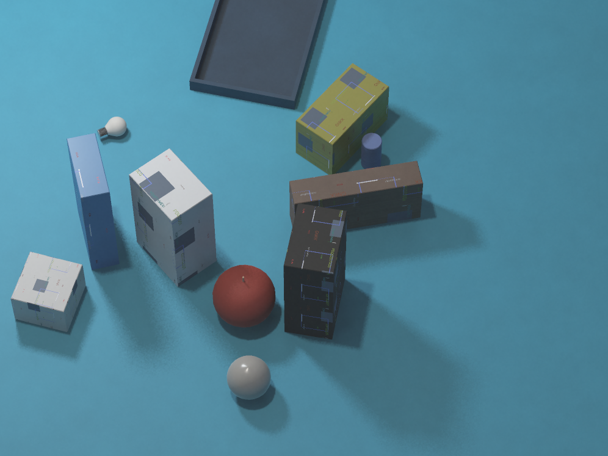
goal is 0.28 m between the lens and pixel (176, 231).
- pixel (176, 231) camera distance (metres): 2.83
